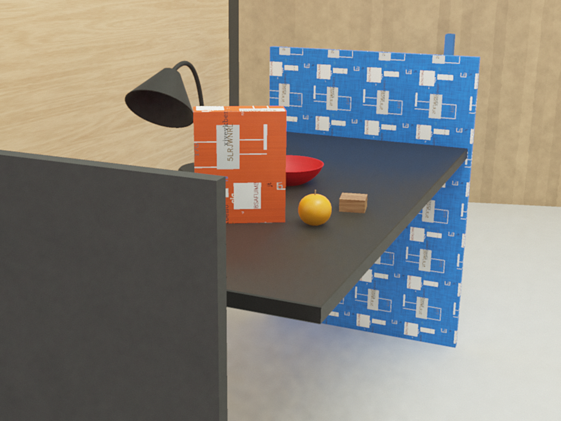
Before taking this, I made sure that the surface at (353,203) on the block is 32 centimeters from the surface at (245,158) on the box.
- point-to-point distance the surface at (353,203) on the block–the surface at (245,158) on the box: 32 centimeters
